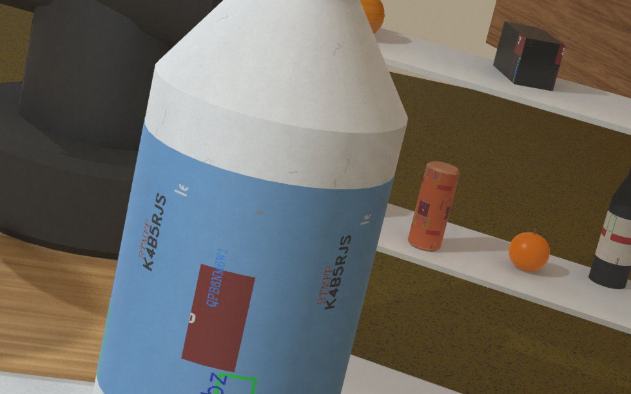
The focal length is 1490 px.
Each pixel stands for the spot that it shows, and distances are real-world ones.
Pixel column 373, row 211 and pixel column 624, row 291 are 203.3 centimeters apart.
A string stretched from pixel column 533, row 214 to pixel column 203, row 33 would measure 343.8 centimeters.
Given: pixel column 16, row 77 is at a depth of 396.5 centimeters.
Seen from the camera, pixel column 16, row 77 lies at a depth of 396.5 centimeters.
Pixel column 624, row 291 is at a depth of 237.1 centimeters.
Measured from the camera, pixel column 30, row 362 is 44 centimeters away.
